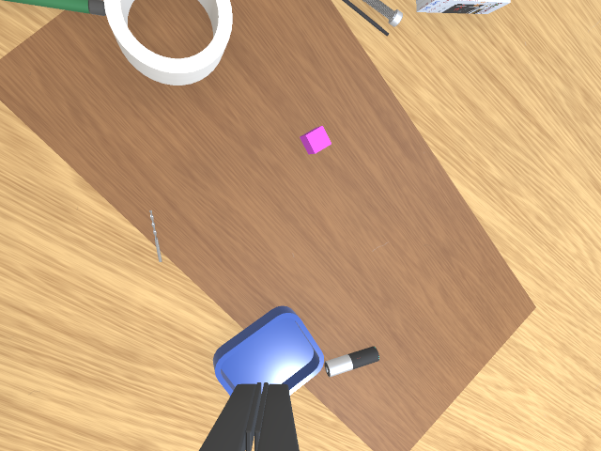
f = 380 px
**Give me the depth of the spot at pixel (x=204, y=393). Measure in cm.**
41.5 centimeters.

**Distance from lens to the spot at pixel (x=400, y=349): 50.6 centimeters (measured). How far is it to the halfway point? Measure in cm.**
25.3 centimeters.

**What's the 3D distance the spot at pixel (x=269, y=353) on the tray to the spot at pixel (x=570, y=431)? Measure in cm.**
56 centimeters.

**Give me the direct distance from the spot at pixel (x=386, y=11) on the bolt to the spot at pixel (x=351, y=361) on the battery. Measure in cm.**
40.6 centimeters.

